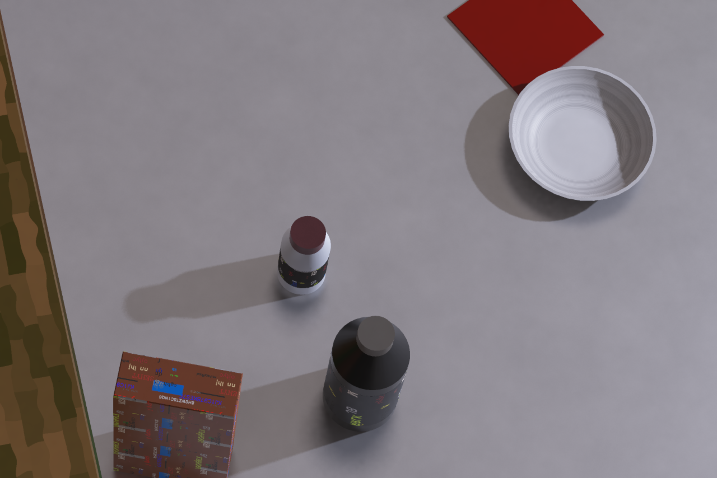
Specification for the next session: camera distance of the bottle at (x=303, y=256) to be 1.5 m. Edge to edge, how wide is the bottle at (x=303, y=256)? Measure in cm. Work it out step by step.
Depth ≈ 220.1 cm
Endpoints: (280, 250), (328, 259)
Span in the image = sqrt((328 - 280)^2 + (259 - 250)^2) = 49 px
Focal length ≈ 2610 px
Actual span = depth * span in the image / focal length = 220.1 * 49 / 2610 = 4.1 cm
